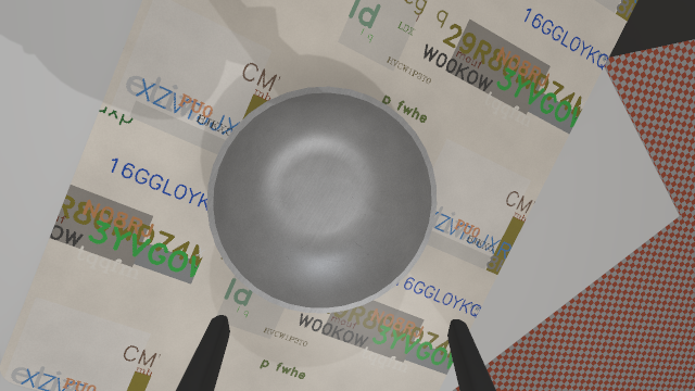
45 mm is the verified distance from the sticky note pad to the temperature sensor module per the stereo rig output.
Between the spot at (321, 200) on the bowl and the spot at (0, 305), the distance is 190 mm.
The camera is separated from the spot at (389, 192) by 238 mm.
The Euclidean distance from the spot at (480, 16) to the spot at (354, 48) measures 79 mm.
